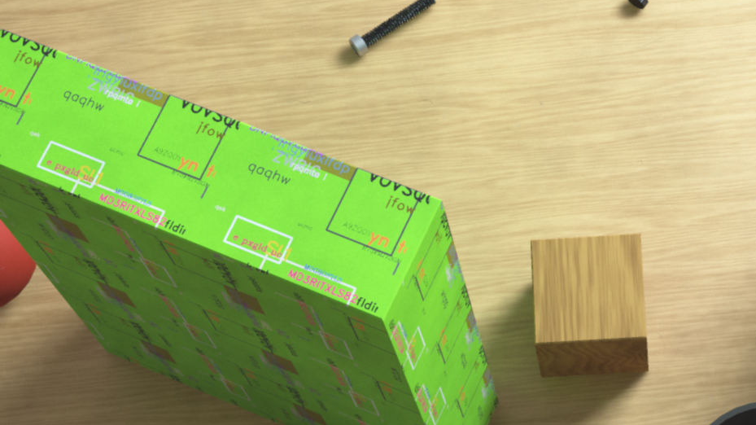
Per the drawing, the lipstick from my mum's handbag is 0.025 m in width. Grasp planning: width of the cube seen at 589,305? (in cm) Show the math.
Distance: about 111.9 cm
Edge pixels: (533, 308), (644, 302)
Apparent span = sqrt((644 - 533)^2 + (308 - 302)^2) = 111 px
Focal length: about 2180 px
Actual span = distance * apparent span / focal length = 111.9 * 111 / 2180 = 5.7 cm
